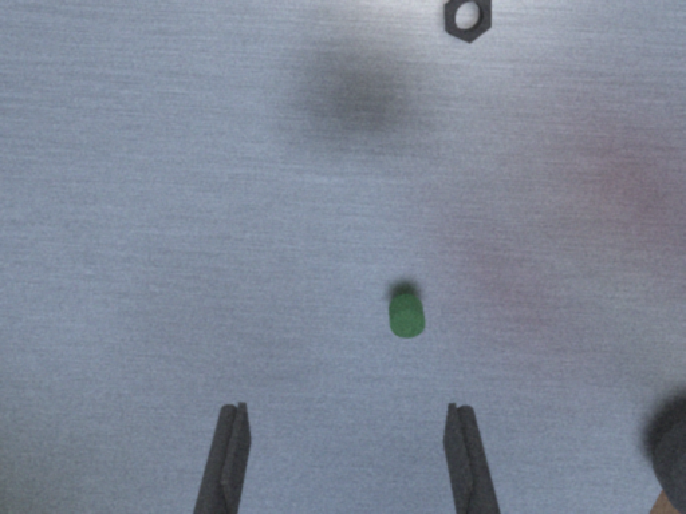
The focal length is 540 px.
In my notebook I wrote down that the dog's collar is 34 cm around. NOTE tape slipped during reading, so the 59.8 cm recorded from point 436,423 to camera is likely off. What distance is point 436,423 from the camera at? 31.6 cm
